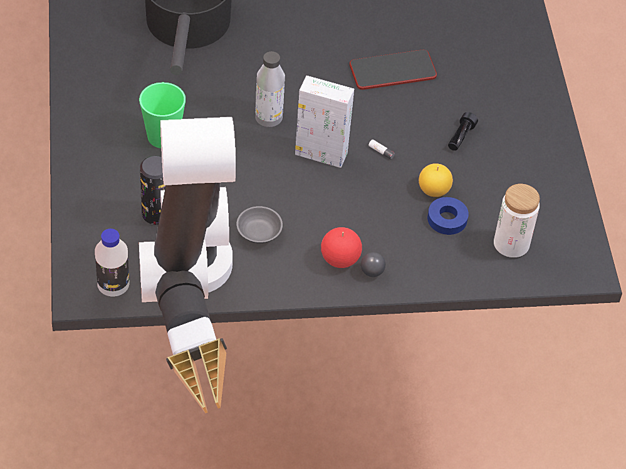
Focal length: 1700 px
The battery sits 10.2 feet from the camera.
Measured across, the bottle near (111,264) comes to 0.2 feet.
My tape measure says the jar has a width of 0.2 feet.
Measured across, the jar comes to 0.2 feet.
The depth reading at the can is 9.6 feet.
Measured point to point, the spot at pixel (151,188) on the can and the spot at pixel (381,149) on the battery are 1.5 feet apart.
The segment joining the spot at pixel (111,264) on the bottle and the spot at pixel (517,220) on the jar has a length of 2.3 feet.
